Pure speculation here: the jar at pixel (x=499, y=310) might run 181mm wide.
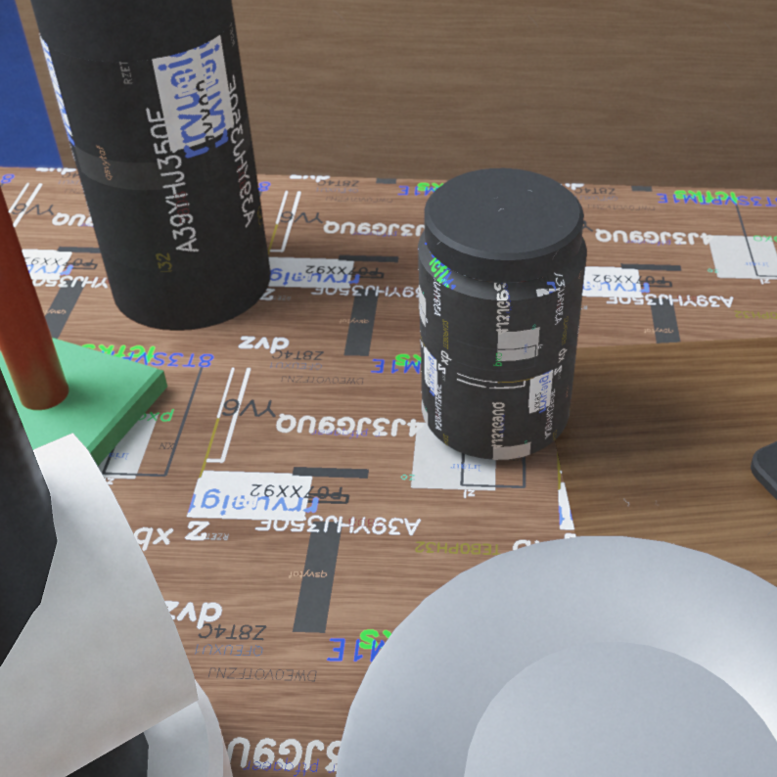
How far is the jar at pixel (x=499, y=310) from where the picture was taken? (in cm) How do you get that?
Physical size ≈ 6.8 cm
Edges: (420, 314), (579, 314)
Apparent size = 579 − 420 = 159 px
Focal length ≈ 1020 px
Distance from the camera = focal length × physical size ÷ apparent size = 1020 × 6.8 ÷ 159 = 43.6 cm
